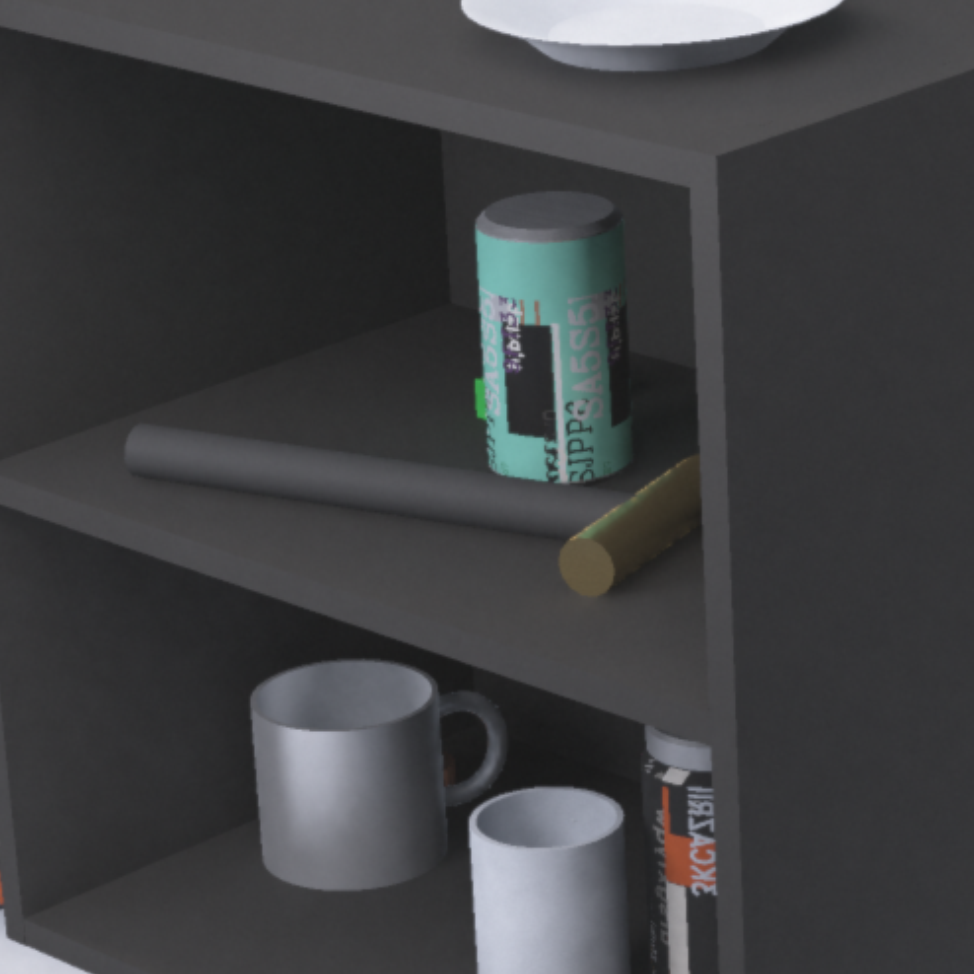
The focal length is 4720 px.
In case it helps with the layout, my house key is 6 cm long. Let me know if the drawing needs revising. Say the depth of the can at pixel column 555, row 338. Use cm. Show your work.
Physical span ≈ 12.9 cm
Edges: (548, 191), (560, 481)
Span in the image = √((560 - 548)² + (481 - 191)²) = 290 px
Depth = focal length × physical span / span in the image = 4720 × 12.9 / 290 = 210.0 cm
